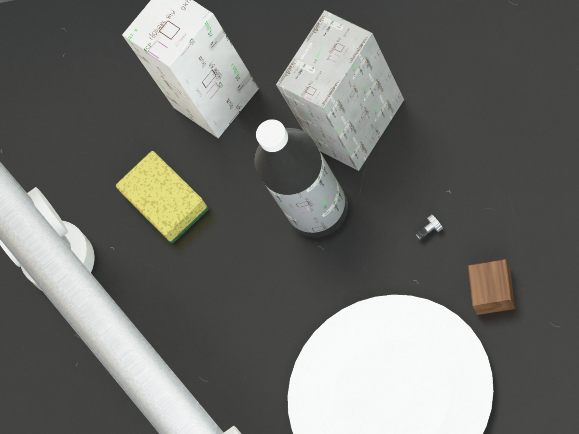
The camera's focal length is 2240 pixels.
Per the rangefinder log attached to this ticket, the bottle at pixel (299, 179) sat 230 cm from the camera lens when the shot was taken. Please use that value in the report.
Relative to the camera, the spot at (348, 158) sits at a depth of 243 cm.
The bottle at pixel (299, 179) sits 230 cm from the camera.
